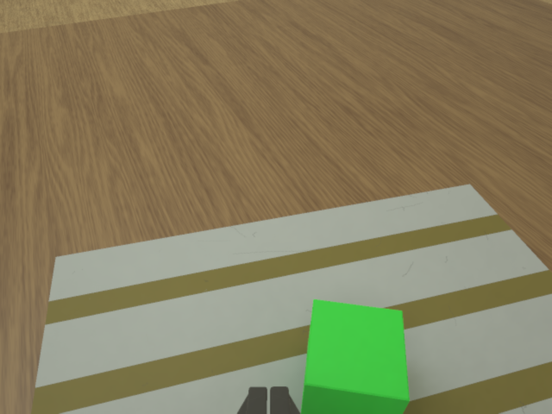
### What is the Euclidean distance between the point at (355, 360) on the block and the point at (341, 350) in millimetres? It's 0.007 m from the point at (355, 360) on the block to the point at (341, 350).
7 millimetres

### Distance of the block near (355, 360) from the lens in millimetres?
175 millimetres

